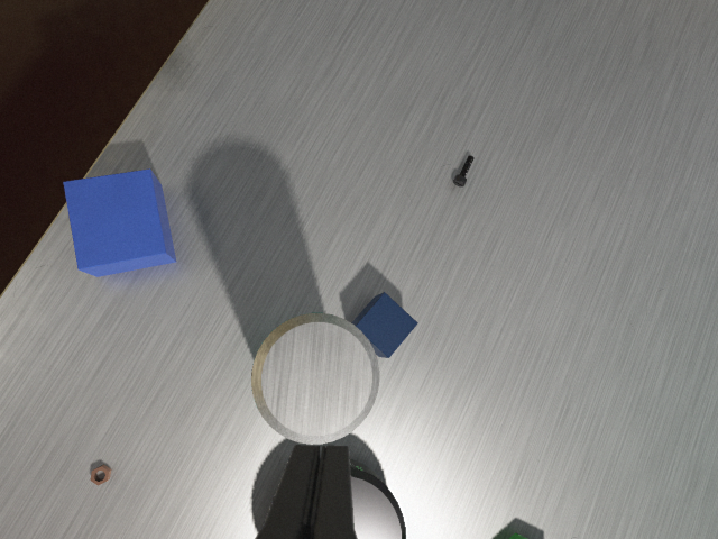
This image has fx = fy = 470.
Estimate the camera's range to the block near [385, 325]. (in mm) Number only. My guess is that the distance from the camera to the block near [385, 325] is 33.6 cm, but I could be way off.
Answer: 305
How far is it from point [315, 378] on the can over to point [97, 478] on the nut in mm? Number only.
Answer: 190
